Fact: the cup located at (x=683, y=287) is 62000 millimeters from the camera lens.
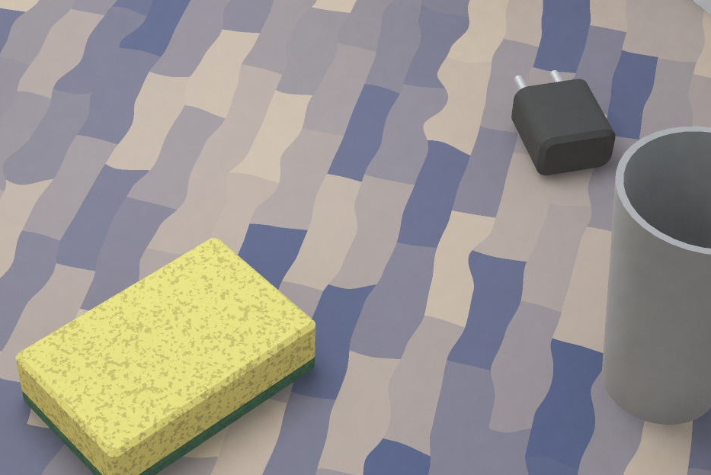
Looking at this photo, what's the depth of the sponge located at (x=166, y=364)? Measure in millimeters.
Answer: 639 millimeters
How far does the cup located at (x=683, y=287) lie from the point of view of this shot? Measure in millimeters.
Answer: That 62000 millimeters doesn't fit this picture. I'd estimate 592 millimeters.
